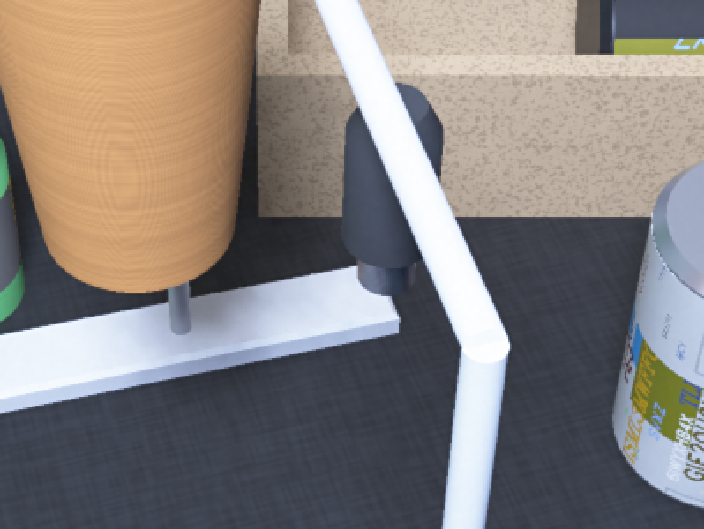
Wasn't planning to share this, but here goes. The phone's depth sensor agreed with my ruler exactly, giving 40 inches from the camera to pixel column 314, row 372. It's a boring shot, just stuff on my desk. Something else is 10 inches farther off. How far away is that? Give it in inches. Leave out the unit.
50
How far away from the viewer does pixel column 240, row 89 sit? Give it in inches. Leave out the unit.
25.2
